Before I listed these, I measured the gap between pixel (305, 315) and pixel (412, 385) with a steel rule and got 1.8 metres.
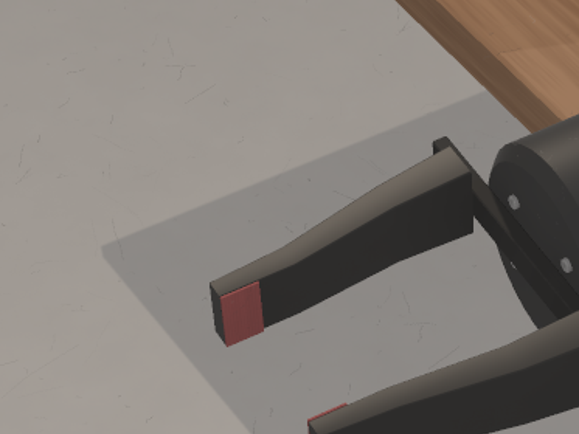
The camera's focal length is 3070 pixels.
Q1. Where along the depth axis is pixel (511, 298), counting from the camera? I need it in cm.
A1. Depth: 312.7 centimeters.

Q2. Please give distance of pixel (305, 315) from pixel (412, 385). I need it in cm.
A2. I get 180 centimeters.

